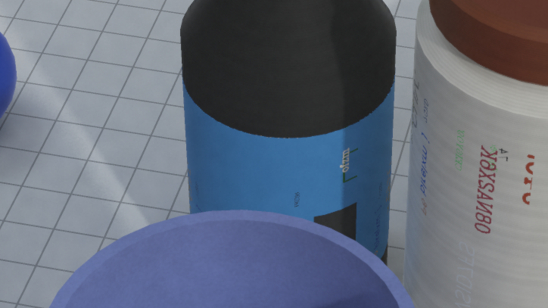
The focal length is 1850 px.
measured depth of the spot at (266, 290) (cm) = 39.8
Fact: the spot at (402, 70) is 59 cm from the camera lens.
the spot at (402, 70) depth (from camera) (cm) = 59
